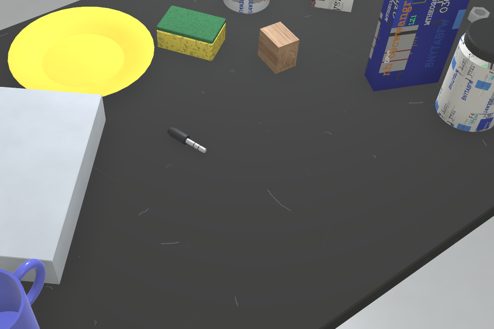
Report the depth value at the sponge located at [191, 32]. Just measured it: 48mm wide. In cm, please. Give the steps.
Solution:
Real size = 4.8 cm (your figure)
Edge pixels: (185, 54), (196, 11)
Size in the image = √((196 - 185)² + (54 - 11)²) = 44 px
Focal length ≈ 640 px
Distance = focal length × real size / size in the image = 640 × 4.8 / 44 = 69.8 cm
